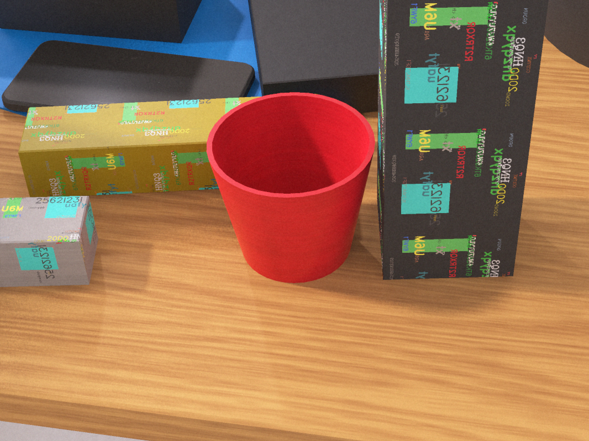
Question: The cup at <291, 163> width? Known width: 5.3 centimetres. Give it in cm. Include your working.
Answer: True size = 5.3 cm (given)
Answer: 5.3 cm
